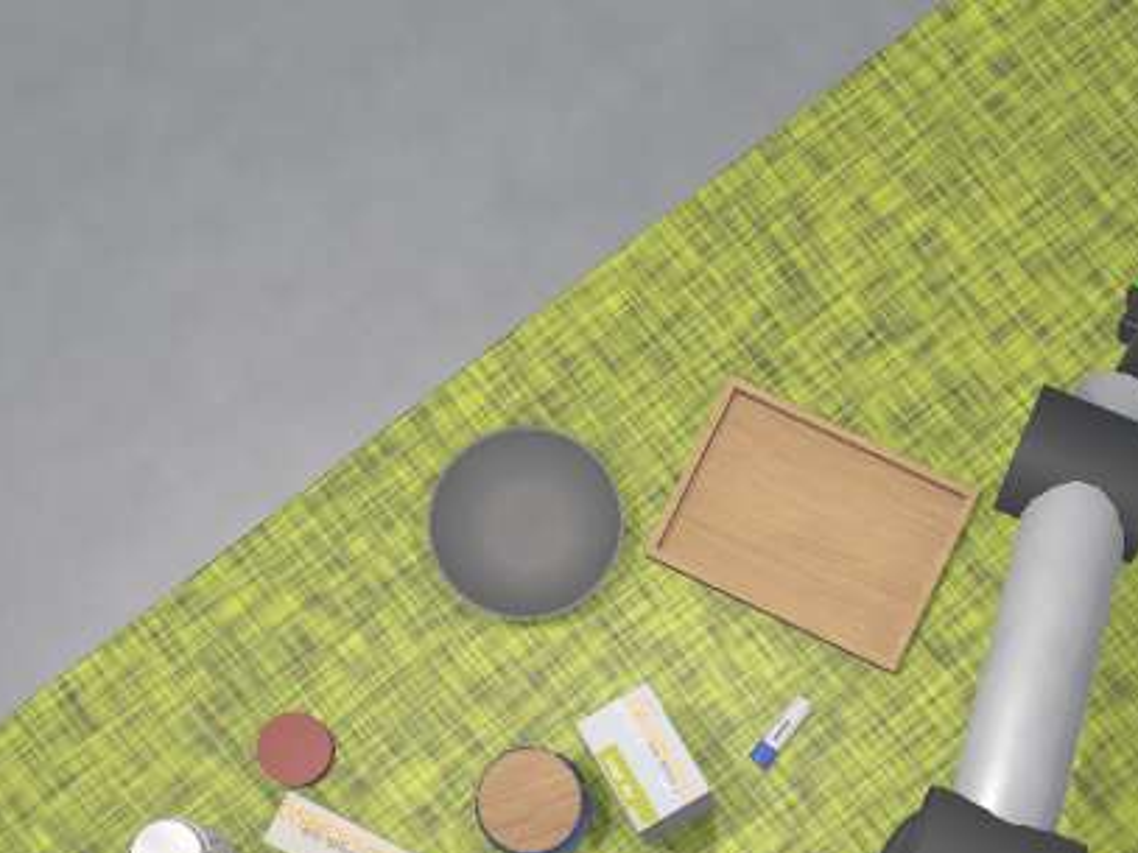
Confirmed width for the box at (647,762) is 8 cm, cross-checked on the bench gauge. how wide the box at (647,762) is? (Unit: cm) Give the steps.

True span ≈ 8.0 cm, as given
No estimate is needed, so the answer is 8.0 cm.
